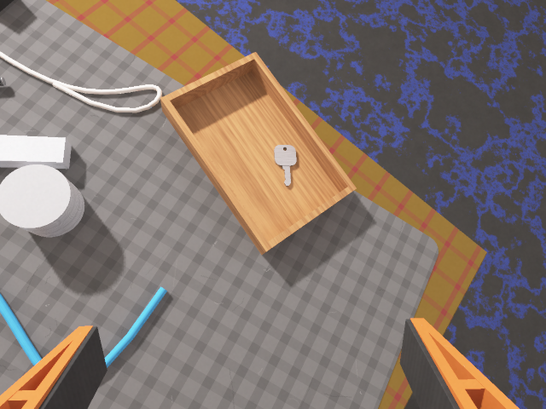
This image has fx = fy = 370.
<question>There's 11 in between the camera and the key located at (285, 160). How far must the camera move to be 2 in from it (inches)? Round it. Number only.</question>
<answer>9</answer>
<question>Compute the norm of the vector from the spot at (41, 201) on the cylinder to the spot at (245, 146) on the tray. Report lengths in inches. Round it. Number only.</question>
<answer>5</answer>
